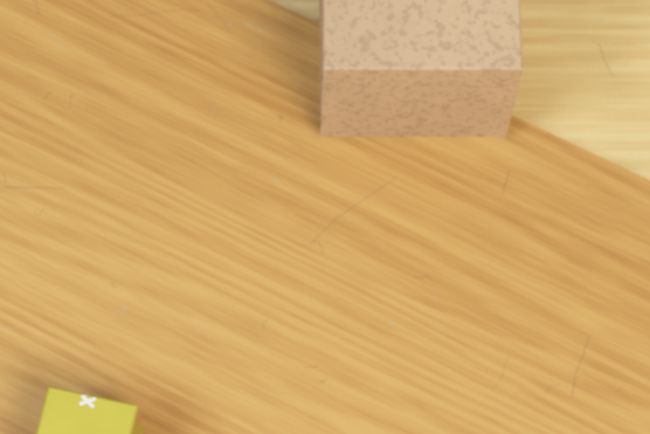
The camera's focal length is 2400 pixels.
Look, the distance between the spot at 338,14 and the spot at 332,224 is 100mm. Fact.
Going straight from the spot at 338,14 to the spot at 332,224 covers 100mm.
